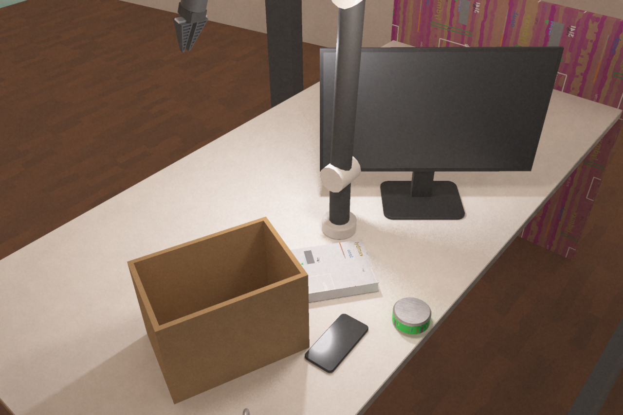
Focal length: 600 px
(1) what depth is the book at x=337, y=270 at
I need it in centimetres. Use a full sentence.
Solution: Along the camera's viewing axis, the book at x=337, y=270 is 142.8 cm out.
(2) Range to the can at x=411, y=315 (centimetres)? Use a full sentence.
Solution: Measured from the camera, the can at x=411, y=315 is 131.1 cm away.
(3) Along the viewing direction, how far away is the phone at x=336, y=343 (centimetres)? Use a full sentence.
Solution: Relative to the camera, the phone at x=336, y=343 sits at a depth of 128.7 cm.
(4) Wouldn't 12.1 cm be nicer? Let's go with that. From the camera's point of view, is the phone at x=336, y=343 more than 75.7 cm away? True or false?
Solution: True.
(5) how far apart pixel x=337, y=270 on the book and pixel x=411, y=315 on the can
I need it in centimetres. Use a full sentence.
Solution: The vector from pixel x=337, y=270 on the book to pixel x=411, y=315 on the can has a length of 21.4 cm.
